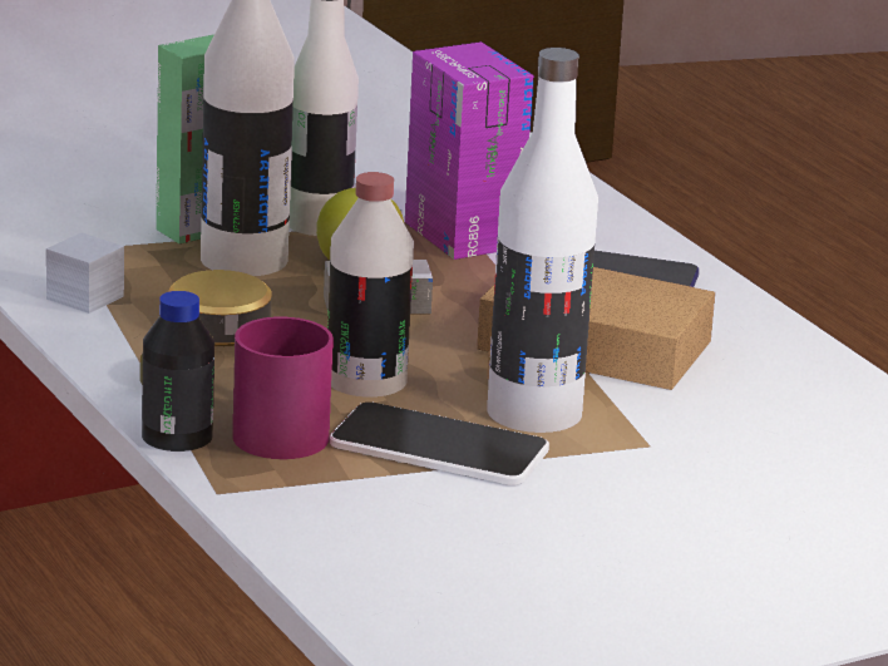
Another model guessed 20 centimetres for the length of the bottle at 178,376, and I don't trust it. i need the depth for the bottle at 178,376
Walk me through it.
Physical span ≈ 12.3 cm
Edge pixels: (178, 291), (178, 450)
Span in pixels = 450 − 291 = 159 px
Focal length ≈ 3280 px
Distance = focal length × physical span / span in pixels = 3280 × 12.3 / 159 = 253.7 cm
